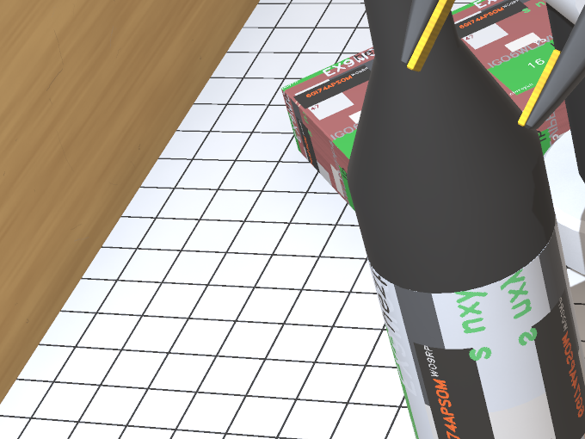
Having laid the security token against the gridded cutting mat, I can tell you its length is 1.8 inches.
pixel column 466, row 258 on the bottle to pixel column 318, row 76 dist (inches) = 14.7
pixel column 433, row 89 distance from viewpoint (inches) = 32.3
